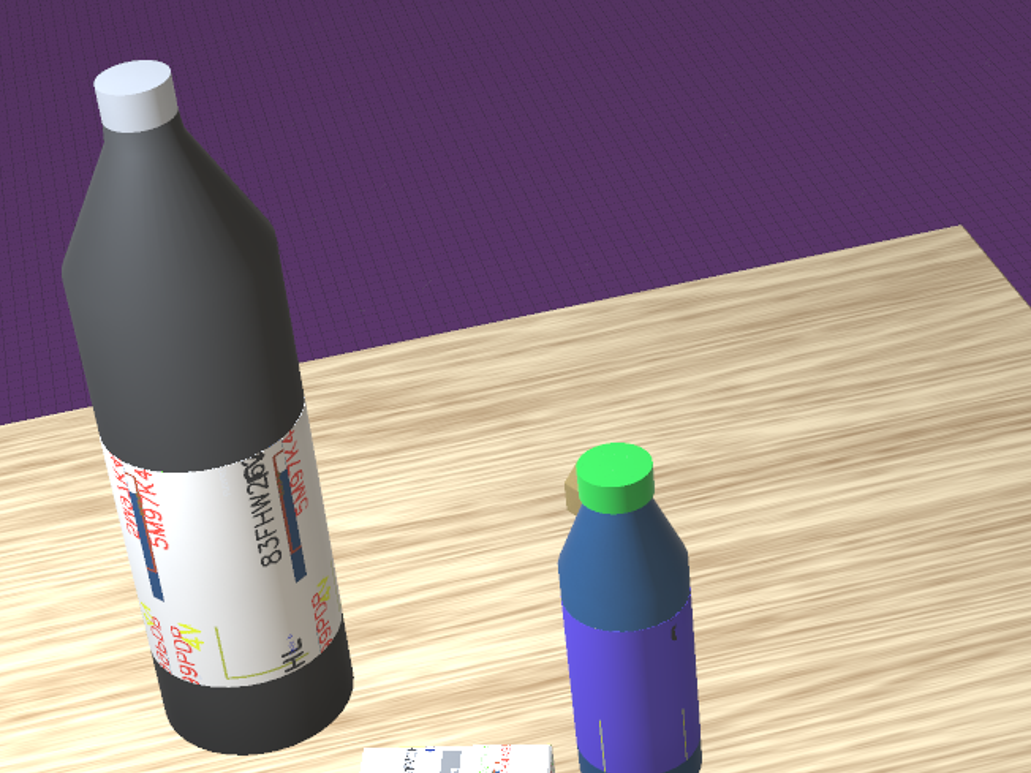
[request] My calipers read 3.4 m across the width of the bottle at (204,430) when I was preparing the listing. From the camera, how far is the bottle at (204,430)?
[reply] 37.1in
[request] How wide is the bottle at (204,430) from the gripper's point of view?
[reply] About 3.4in, going by the photo. Is 3.4 m a typo?
